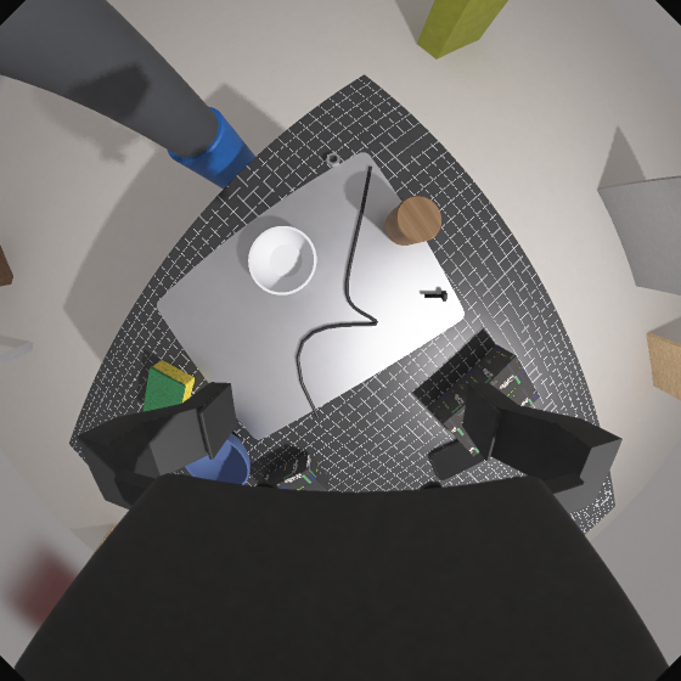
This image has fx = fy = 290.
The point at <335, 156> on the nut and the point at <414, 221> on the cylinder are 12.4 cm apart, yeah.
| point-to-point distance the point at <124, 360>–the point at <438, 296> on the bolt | 42.5 cm. |
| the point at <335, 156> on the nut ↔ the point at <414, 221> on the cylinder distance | 12.4 cm. |
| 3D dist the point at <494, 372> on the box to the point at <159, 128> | 42.2 cm. |
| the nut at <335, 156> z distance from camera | 26.9 cm. |
